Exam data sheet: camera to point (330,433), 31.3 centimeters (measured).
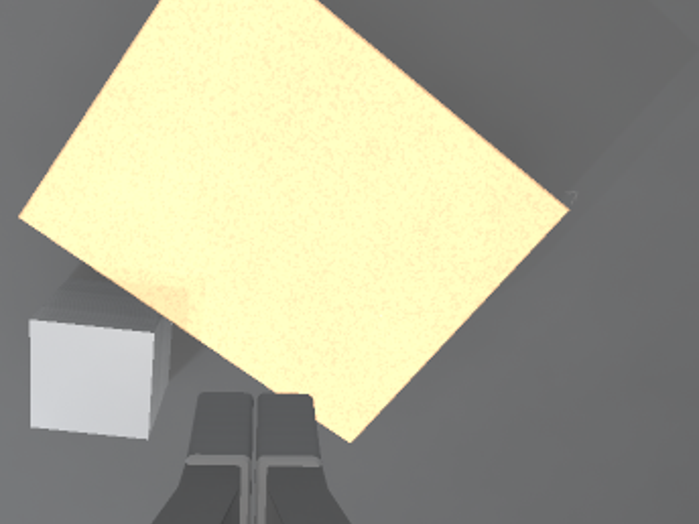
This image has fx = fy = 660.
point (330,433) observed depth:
31.3 centimeters
